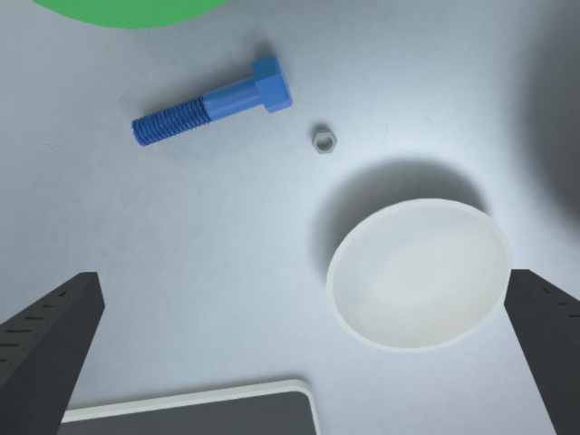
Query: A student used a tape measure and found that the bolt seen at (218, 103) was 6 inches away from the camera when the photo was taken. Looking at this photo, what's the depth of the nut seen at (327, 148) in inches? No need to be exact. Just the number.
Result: 7
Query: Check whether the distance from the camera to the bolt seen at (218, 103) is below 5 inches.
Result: nope
